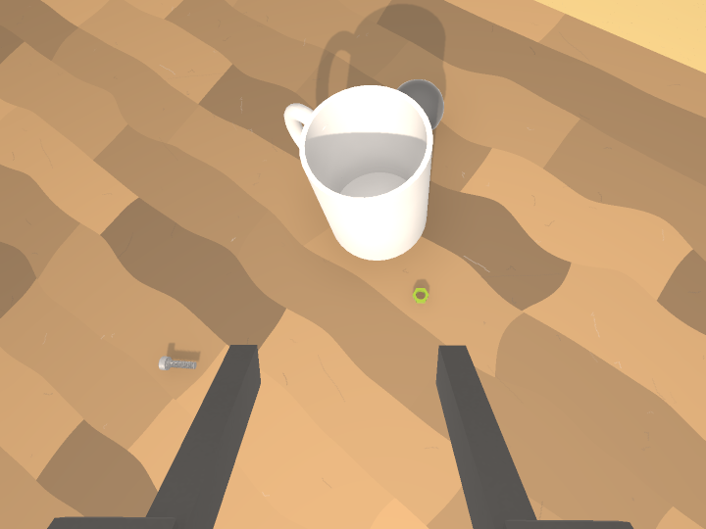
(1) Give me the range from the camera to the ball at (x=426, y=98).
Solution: Somewhere near 0.31 m.
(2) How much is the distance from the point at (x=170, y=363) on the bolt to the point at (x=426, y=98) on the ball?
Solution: It's about 0.26 m.
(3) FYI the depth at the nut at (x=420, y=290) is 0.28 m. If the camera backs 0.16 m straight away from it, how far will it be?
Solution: It works out to 0.44 m.
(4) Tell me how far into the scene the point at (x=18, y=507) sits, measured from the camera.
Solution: 0.28 m.
